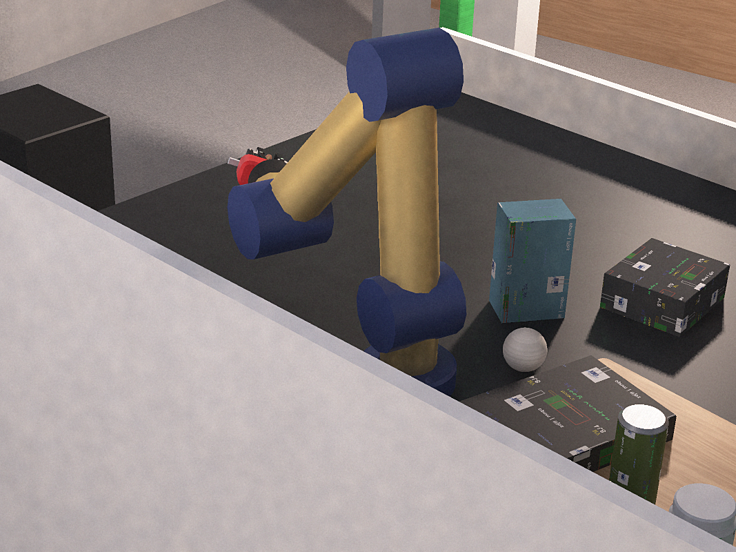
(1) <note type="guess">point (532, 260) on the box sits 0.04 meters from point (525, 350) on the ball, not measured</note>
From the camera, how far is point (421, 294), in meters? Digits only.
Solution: 1.65
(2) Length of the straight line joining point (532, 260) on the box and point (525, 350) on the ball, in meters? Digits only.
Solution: 0.15
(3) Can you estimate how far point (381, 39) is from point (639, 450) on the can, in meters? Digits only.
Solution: 0.53
